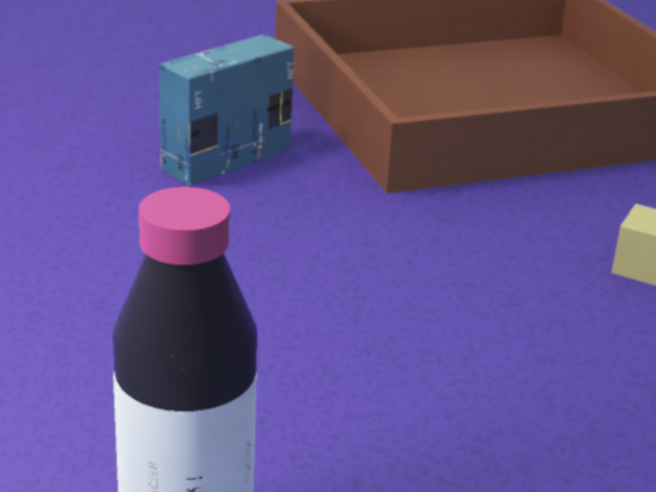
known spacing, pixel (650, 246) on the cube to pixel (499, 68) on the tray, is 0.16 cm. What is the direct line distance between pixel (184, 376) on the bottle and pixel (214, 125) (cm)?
37.6 cm

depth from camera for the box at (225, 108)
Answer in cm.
77.8 cm

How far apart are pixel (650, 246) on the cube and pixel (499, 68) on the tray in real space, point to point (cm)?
0.16 cm can't be right. It looks like about 31.1 cm.

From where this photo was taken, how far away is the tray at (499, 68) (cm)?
97.4 cm

